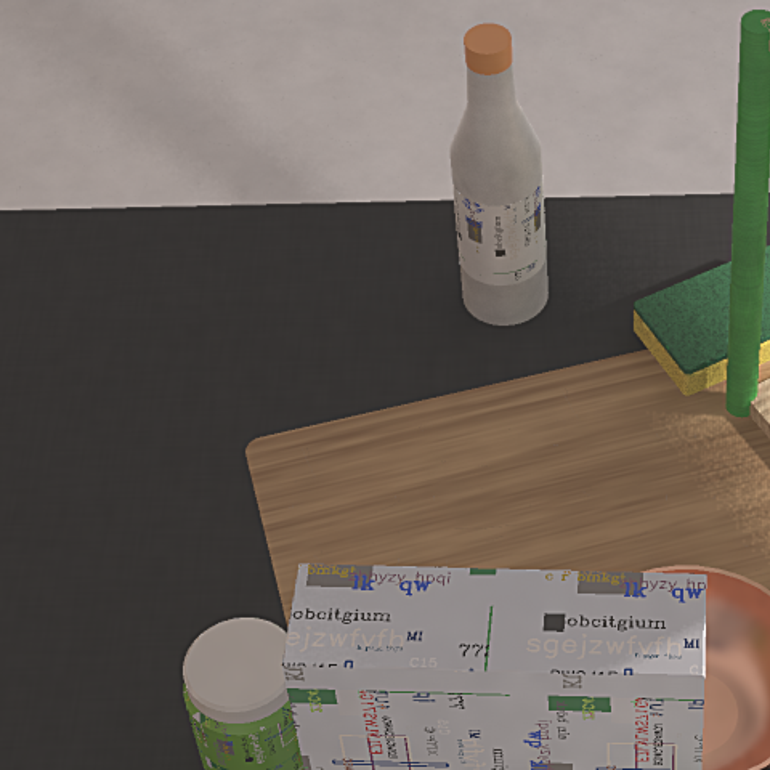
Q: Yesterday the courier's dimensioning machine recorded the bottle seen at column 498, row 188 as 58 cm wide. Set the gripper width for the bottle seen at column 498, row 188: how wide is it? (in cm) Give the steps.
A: 58 cm can't be right, so I'll go by the picture.
Depth ≈ 144.3 cm
Opposite edges: (453, 177), (541, 170)
Apparent span = √((541 - 453)² + (177 - 170)²) = 88 px
Focal length ≈ 2210 px
Real span = depth · apparent span / focal length = 144.3 · 88 / 2210 = 5.7 cm
